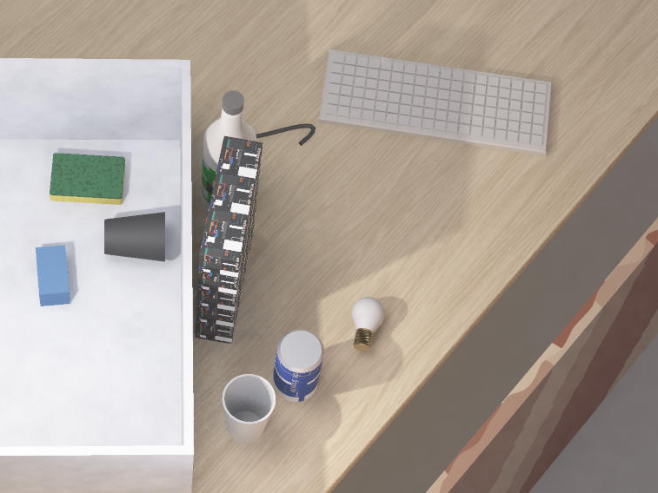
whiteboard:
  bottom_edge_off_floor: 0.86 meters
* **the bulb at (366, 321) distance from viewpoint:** 2.74 meters
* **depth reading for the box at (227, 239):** 2.51 meters
